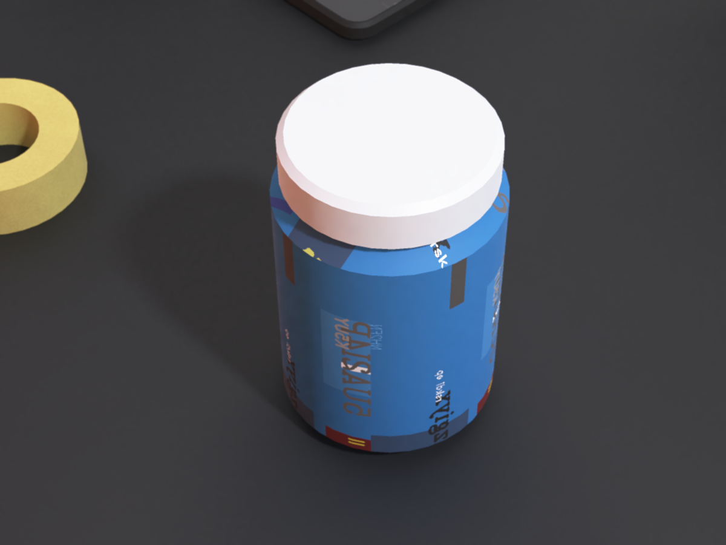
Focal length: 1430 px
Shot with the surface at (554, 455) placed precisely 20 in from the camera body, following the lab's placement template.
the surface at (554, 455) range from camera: 20 in
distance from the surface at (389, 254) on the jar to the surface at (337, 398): 2.8 in
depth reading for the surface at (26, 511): 19.4 in
